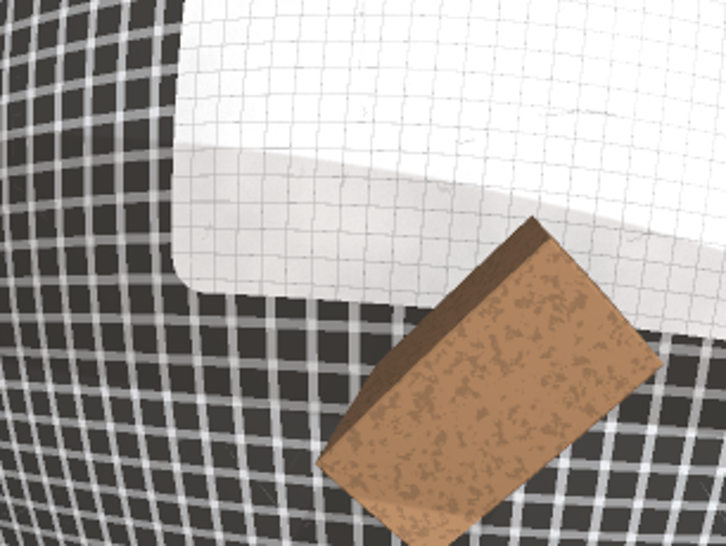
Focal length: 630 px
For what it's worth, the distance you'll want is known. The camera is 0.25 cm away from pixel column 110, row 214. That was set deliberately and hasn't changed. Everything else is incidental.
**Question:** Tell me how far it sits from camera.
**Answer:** I think there's been a mix-up: it looks like 0.251 m, not 0.25 cm.

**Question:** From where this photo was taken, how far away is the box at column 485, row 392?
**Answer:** 0.142 m.

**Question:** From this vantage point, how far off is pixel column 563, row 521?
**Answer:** 0.231 m.

